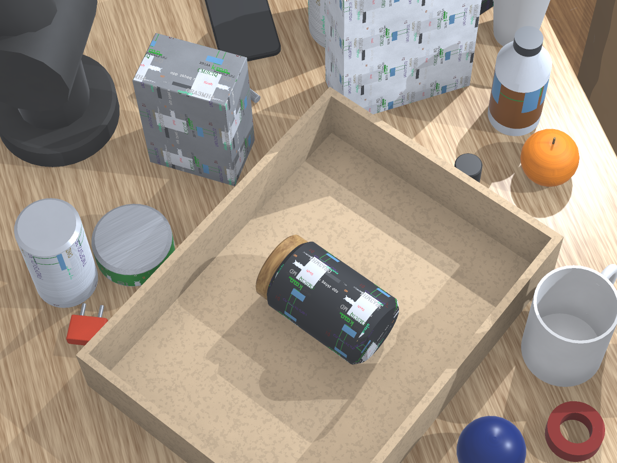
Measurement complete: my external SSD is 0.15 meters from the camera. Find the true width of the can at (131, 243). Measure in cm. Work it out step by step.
Distance ≈ 148.5 cm
Endpoints: (101, 272), (159, 211)
Apparent span = √((159 − 101)² + (272 − 211)²) = 84 px
Focal length ≈ 1410 px
Actual span = distance × apparent span / focal length = 148.5 × 84 / 1410 = 8.8 cm
